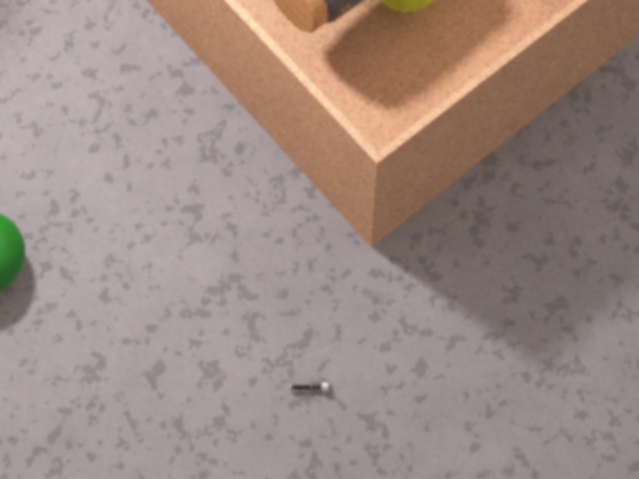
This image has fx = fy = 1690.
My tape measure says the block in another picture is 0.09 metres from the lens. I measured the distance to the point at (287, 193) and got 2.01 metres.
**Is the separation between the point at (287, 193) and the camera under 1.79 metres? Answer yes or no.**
no

